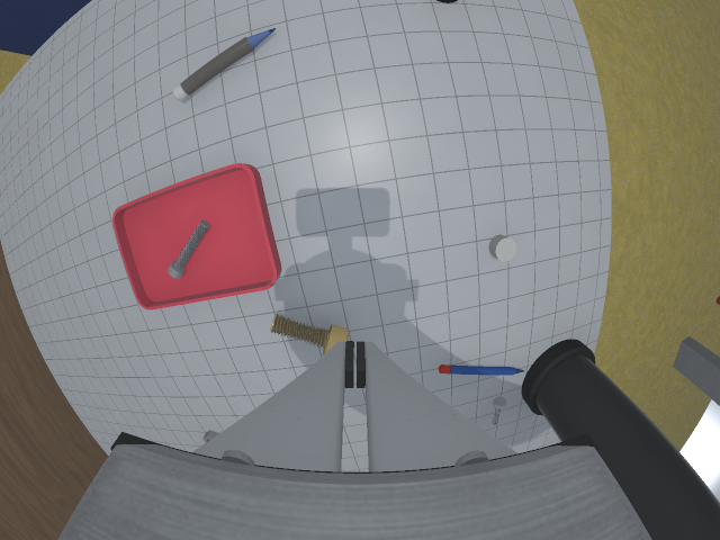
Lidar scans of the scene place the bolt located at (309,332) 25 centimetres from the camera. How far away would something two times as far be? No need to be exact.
50 centimetres

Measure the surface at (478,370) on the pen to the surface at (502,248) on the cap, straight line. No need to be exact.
13 centimetres

